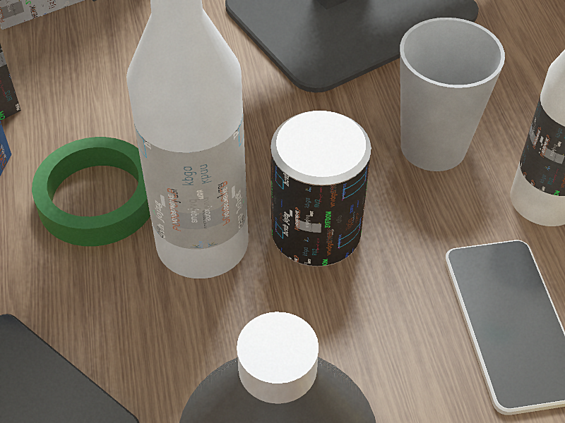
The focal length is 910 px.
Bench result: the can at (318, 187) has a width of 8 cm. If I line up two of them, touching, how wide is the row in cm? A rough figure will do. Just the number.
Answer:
16
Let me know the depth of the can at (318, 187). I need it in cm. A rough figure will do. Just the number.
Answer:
74
